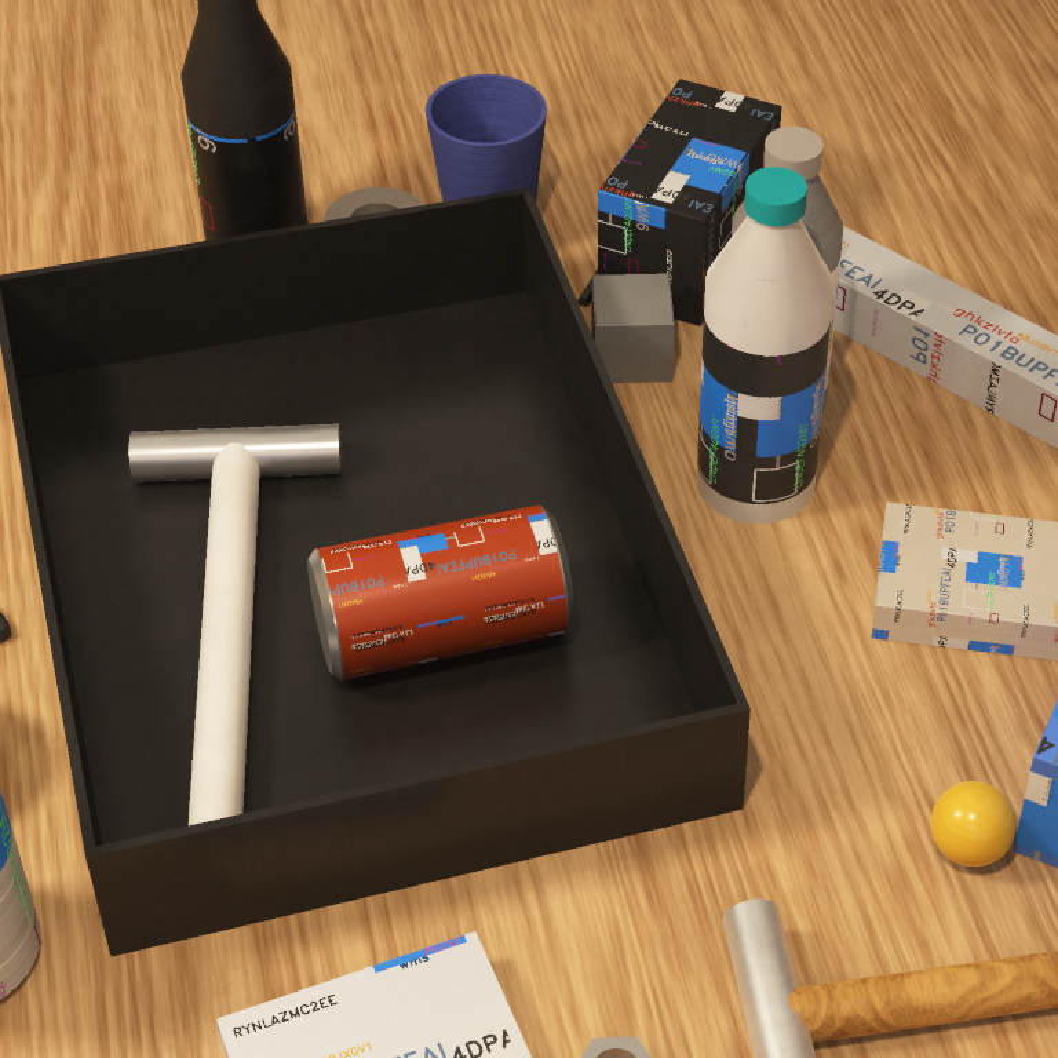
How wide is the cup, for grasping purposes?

64 mm

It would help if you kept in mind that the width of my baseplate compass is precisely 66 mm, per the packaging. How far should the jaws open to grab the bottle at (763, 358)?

63 mm

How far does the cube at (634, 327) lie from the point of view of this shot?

1314 mm

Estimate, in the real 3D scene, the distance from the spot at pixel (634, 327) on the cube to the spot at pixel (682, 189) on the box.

90 mm

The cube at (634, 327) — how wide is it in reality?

45 mm

